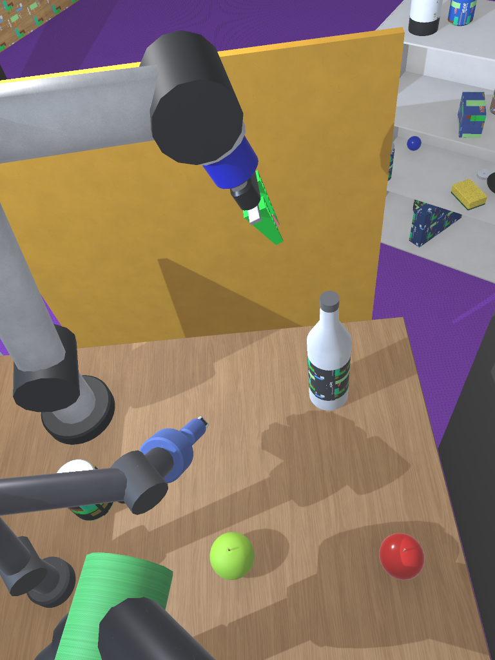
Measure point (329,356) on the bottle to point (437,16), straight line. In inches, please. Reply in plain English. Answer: Going straight from point (329,356) on the bottle to point (437,16) covers 49.9 inches.
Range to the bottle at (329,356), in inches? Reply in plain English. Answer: The bottle at (329,356) has a depth from the camera of 36.1 inches.
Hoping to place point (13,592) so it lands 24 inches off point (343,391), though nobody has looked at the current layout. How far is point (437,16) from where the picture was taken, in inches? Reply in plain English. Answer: The range from the camera to point (437,16) is 63.8 inches.
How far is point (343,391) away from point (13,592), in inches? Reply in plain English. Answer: The Euclidean distance from point (343,391) to point (13,592) measures 24.6 inches.
